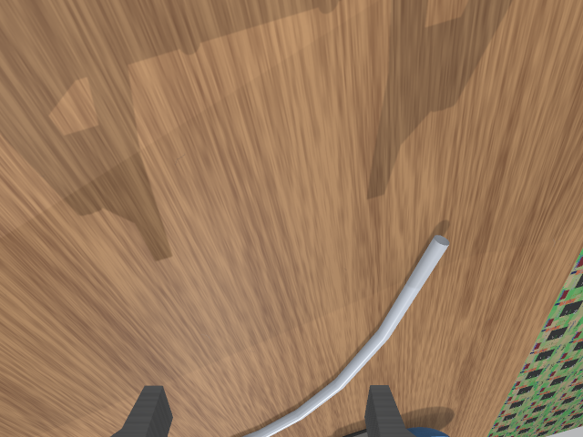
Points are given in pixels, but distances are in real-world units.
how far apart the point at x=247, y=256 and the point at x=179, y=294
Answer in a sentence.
Measured point to point, the point at x=247, y=256 and the point at x=179, y=294 are 3.5 centimetres apart.
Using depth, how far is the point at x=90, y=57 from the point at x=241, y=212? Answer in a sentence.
The 3D distance between the point at x=90, y=57 and the point at x=241, y=212 comes to 6.4 centimetres.
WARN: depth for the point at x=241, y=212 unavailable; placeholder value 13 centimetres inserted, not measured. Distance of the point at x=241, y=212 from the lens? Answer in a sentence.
The scene depth at the point at x=241, y=212 is 12.8 centimetres.
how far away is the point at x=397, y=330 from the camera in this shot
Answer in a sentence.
The distance from the camera to the point at x=397, y=330 is 20 centimetres.
